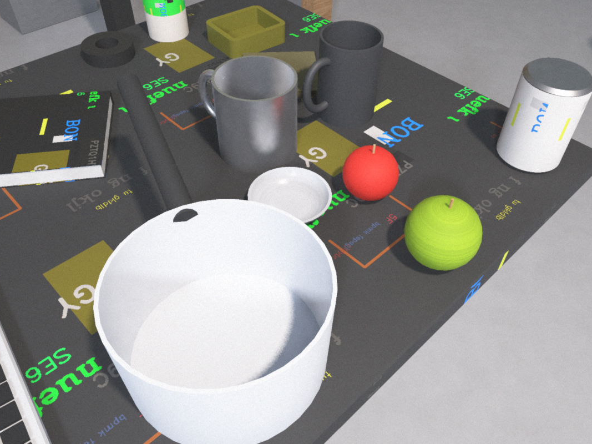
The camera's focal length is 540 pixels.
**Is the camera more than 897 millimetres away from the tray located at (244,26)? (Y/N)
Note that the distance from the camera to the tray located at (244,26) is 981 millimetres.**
Y

